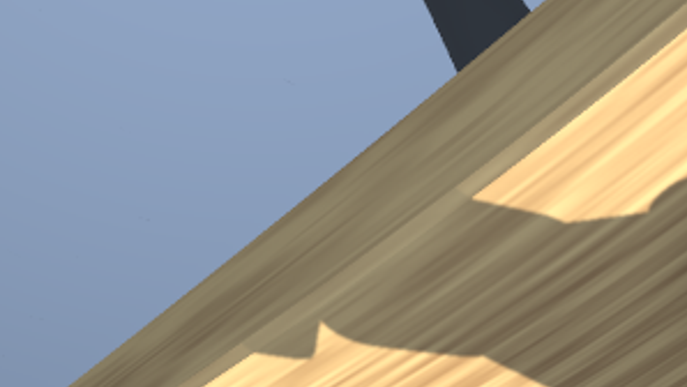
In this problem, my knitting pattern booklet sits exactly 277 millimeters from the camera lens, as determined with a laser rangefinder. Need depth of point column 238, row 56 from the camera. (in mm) 1034
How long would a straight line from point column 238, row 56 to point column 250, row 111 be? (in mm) 93
